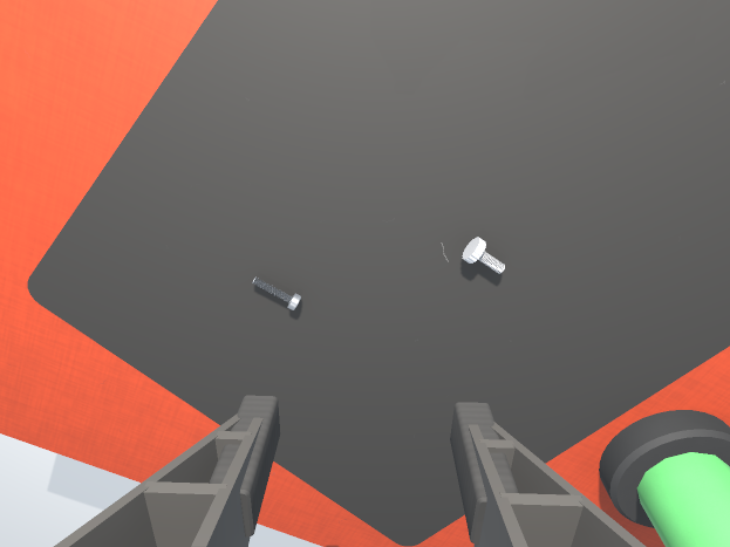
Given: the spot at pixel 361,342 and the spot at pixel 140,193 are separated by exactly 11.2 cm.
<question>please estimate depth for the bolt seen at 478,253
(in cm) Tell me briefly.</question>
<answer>That's 17.6 cm.</answer>
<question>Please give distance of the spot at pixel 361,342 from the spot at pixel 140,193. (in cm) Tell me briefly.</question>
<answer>Straight line: 11.2 cm.</answer>
